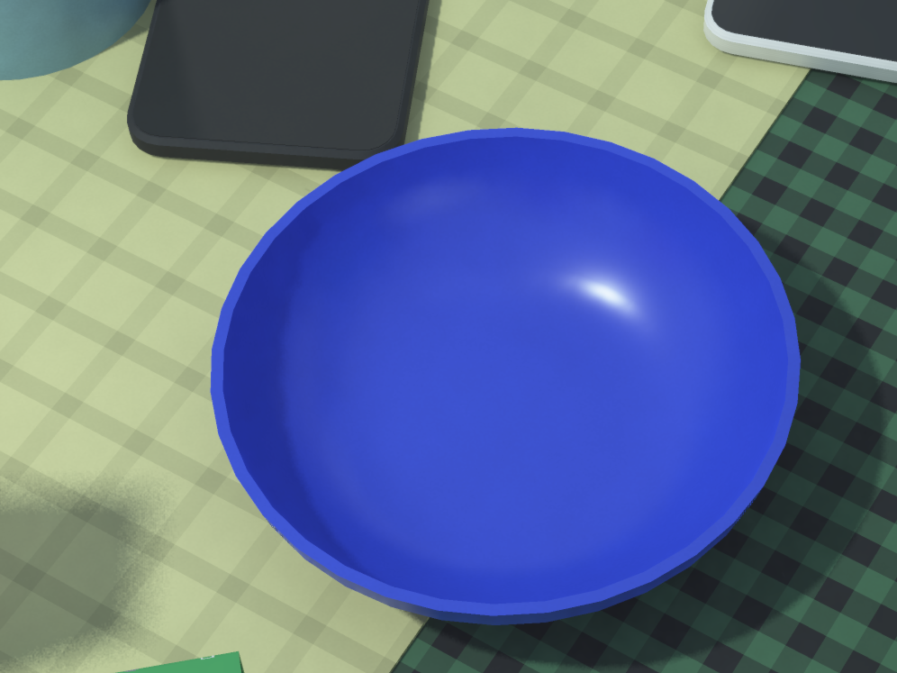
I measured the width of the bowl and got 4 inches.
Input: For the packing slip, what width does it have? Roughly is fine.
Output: 4 inches wide.
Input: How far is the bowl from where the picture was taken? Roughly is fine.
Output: 17 inches.
